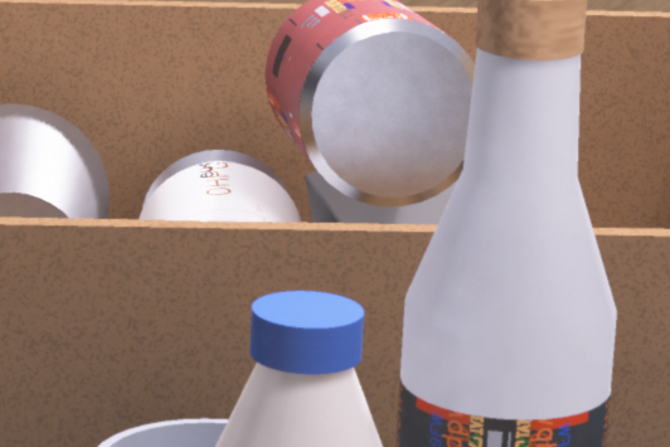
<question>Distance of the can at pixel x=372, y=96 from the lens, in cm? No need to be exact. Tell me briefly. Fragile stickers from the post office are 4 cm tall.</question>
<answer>Close to 113 cm.</answer>
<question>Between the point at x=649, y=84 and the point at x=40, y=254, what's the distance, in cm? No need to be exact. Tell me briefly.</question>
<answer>Around 39 cm, point to point.</answer>
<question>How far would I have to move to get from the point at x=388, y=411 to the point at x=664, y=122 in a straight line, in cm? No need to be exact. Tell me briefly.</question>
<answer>33 cm or so.</answer>
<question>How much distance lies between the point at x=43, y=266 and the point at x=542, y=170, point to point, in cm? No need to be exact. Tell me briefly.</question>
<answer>21 cm or so.</answer>
